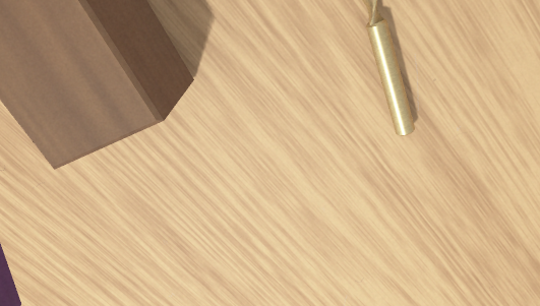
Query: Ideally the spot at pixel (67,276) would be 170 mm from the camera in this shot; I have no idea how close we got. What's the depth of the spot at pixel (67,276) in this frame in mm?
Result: 253
